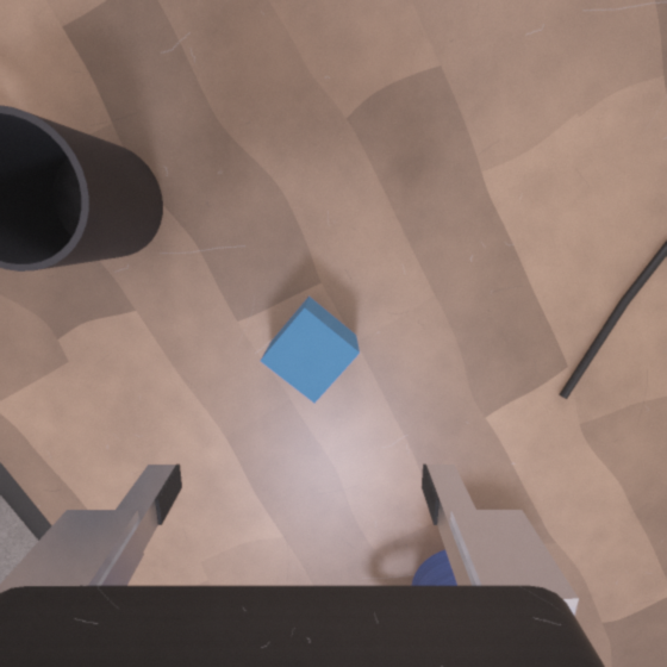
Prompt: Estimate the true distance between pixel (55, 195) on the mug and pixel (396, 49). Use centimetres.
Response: Approx. 21.5 cm

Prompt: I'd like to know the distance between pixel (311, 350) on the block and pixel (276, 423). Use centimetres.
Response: Approx. 8 cm

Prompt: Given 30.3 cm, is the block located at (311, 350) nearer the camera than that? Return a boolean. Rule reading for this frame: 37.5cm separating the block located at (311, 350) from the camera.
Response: False

